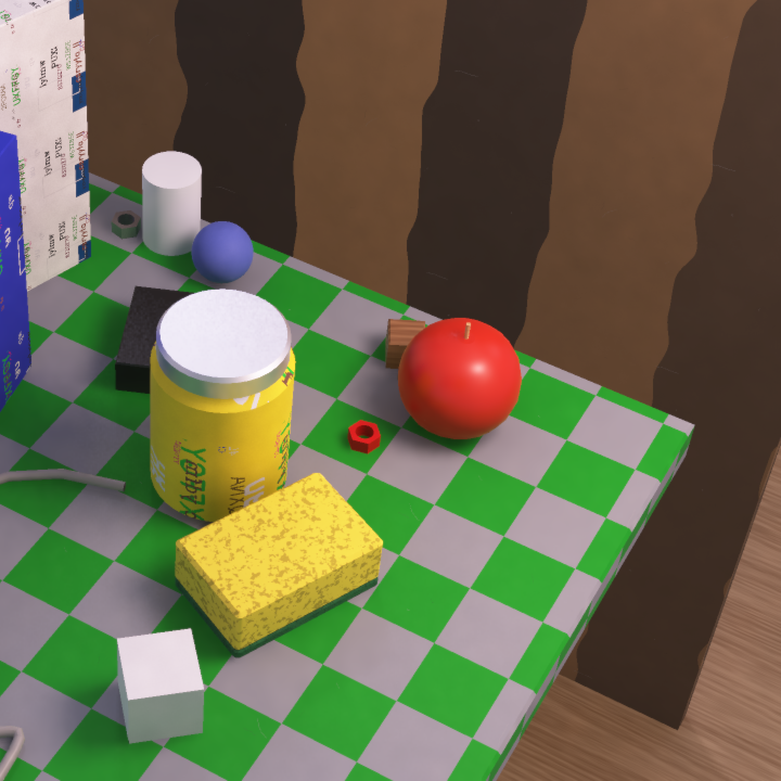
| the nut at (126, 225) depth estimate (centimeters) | 114.9 |
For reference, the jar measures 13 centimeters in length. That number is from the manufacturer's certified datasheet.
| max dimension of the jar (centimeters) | 13 |
